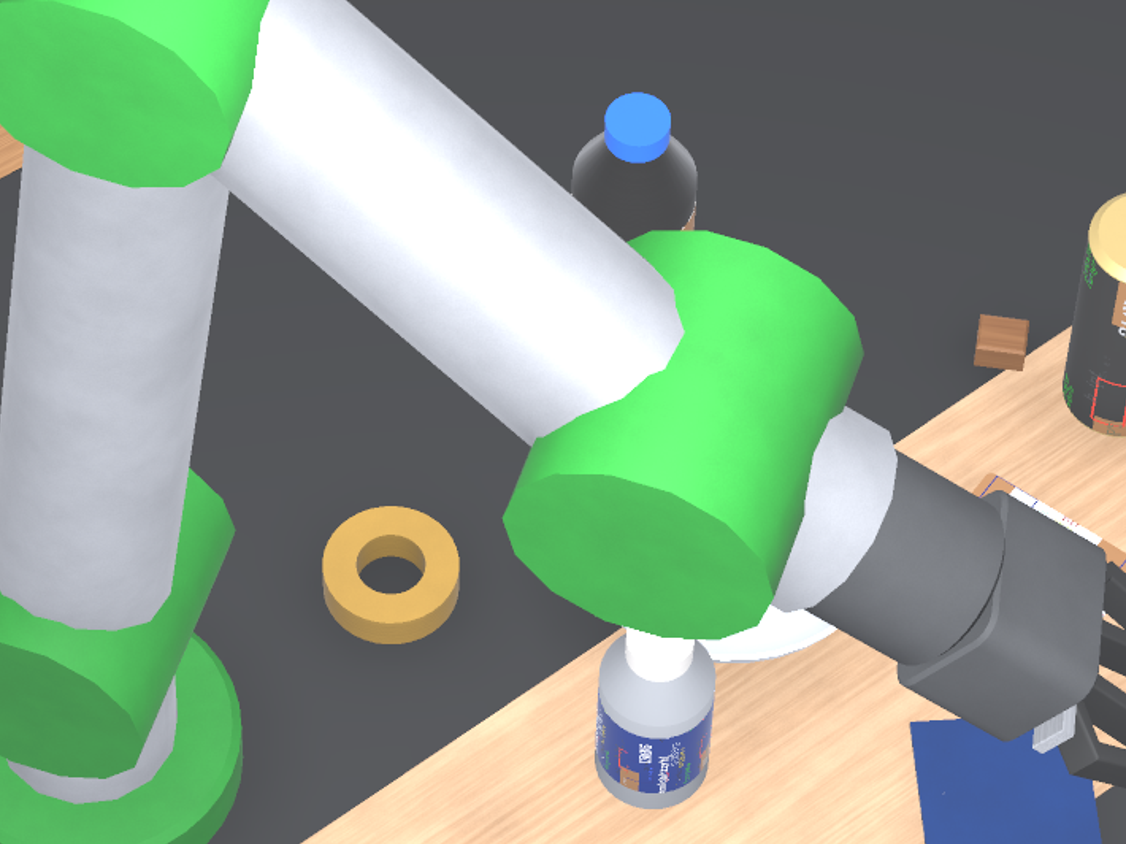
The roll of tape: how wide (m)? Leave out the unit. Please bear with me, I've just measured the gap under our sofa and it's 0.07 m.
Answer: 0.06
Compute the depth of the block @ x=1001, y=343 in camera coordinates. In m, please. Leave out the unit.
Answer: 2.76
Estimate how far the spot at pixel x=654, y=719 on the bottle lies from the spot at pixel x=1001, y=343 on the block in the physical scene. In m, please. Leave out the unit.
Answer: 0.3
